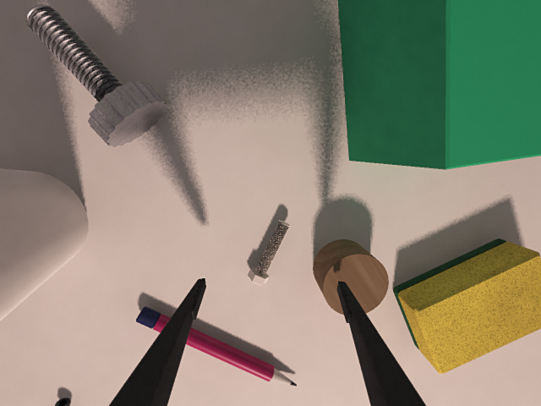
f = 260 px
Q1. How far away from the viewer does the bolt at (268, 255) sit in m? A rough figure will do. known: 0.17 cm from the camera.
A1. 0.17 cm can't be right. It looks like about 0.17 meters.

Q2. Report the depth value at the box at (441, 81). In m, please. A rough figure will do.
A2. 0.08 meters

